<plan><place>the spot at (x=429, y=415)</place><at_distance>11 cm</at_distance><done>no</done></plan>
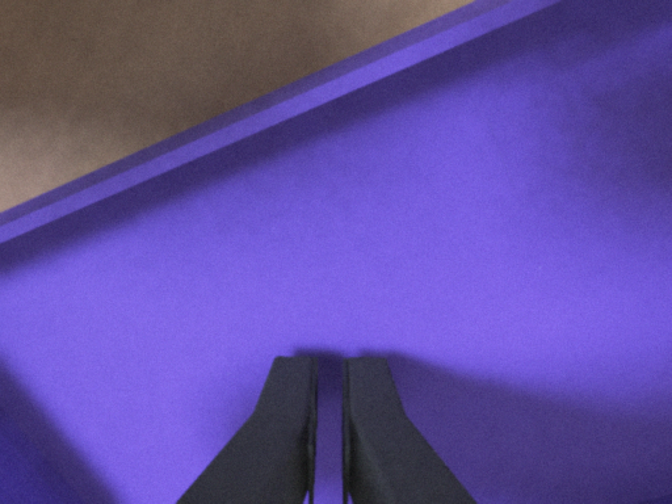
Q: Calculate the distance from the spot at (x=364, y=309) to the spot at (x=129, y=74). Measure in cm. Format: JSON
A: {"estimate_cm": 6}
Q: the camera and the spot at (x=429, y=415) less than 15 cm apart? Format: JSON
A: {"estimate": true}
